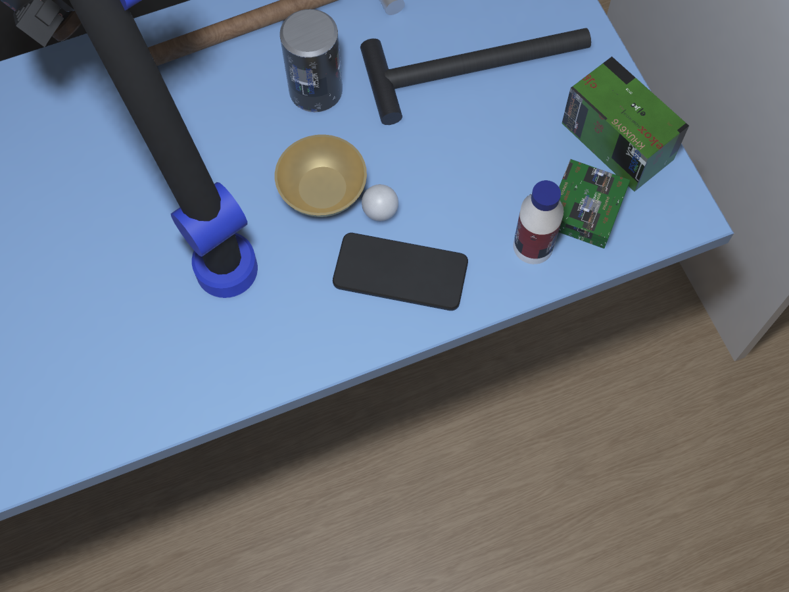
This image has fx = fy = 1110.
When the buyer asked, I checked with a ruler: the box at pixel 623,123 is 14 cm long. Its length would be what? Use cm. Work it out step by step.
Physical size = 14.0 cm, as given
Answer: 14.0 cm
